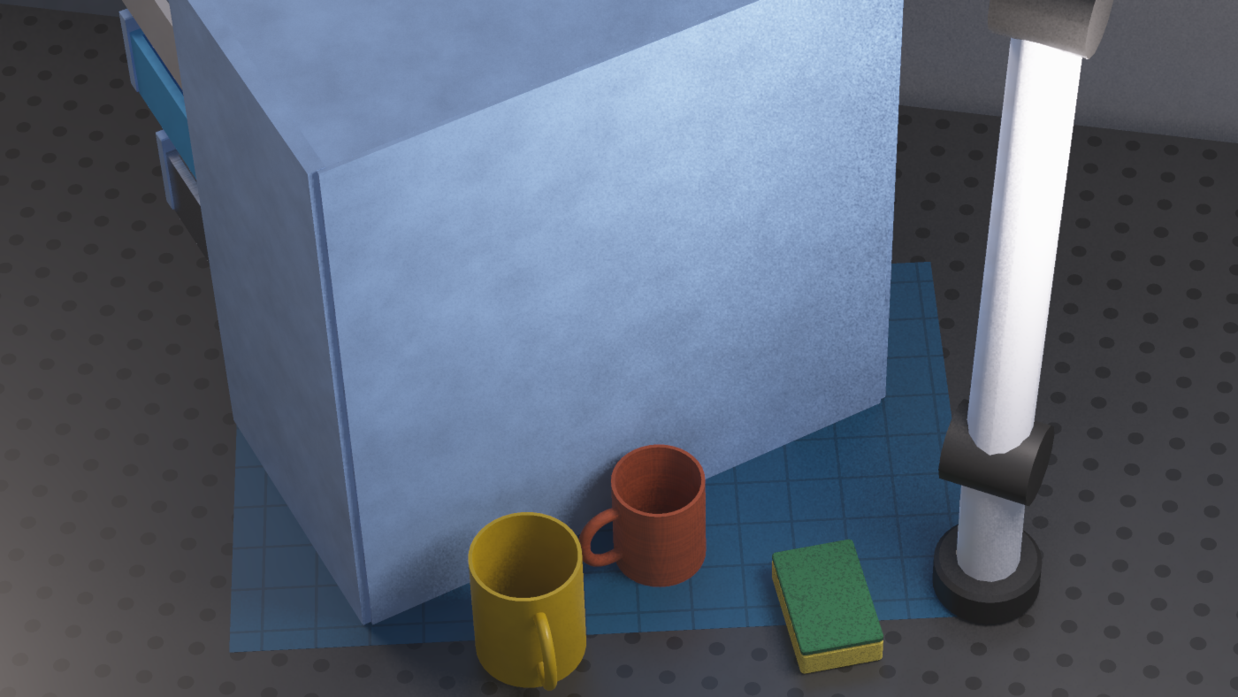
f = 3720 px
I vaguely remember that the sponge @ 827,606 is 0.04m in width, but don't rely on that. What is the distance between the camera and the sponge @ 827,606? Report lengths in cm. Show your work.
Actual size ~ 7.1 cm
Endpoints: (784, 619), (870, 593)
Size in the image = sqrt((870 - 784)**2 + (619 - 593)**2) = 90 px
Distance = focal length * actual size / size in the image = 3720 * 7.1 / 90 = 293.5 cm
